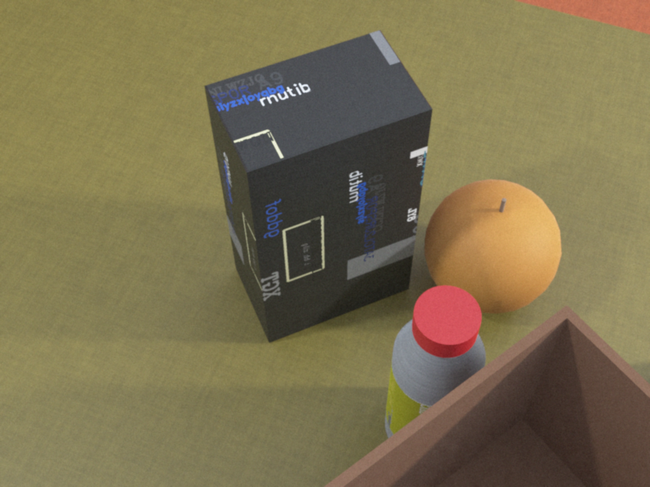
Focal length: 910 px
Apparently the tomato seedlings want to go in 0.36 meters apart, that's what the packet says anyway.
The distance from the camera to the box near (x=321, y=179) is 0.43 meters.
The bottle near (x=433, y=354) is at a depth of 0.41 meters.
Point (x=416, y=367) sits 0.42 meters from the camera.
